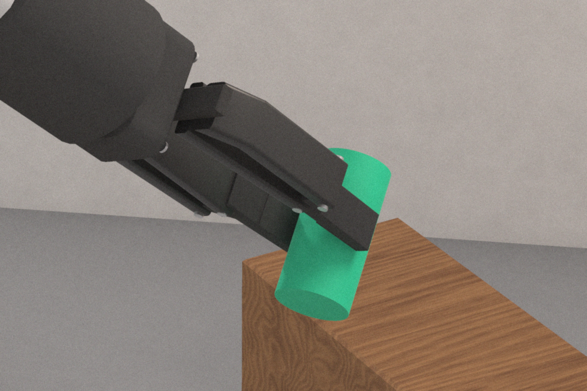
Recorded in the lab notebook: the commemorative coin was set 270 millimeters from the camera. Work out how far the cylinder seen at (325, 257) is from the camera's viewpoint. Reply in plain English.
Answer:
The distance from the camera to the cylinder seen at (325, 257) is 1075 millimeters.
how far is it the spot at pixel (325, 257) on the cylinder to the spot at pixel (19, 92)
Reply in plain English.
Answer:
The segment joining the spot at pixel (325, 257) on the cylinder and the spot at pixel (19, 92) has a length of 183 millimeters.
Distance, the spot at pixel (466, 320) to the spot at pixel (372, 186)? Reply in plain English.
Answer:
The straight-line distance between the spot at pixel (466, 320) and the spot at pixel (372, 186) is 1583 millimeters.
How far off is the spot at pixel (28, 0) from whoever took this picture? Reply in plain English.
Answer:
The spot at pixel (28, 0) has a depth from the camera of 931 millimeters.
